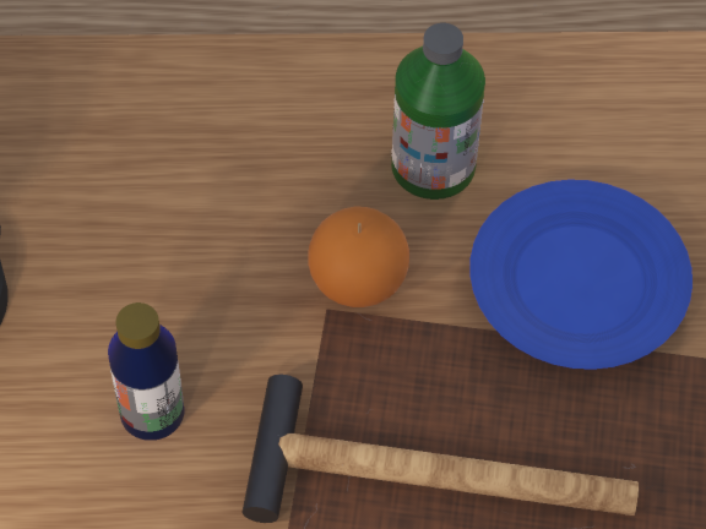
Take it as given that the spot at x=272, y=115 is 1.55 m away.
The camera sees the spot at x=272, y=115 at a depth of 1.55 m.
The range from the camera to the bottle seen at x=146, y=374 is 1.32 m.
